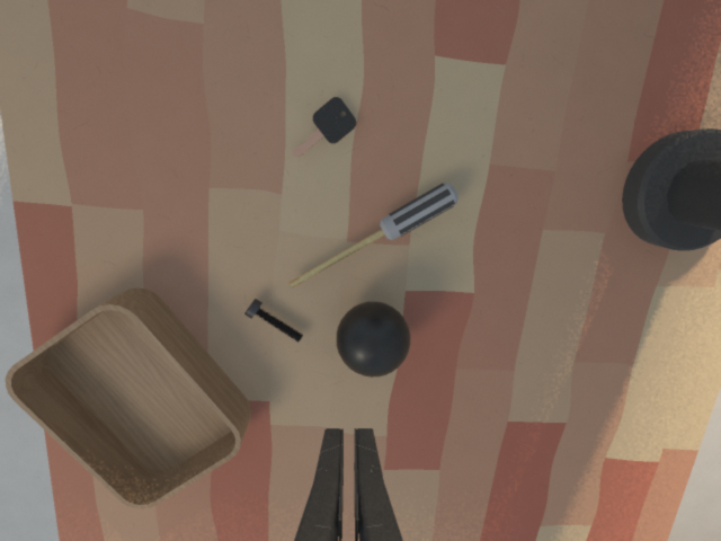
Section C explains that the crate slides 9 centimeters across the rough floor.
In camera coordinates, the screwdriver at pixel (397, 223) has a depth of 29 centimeters.
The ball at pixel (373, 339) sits 27 centimeters from the camera.
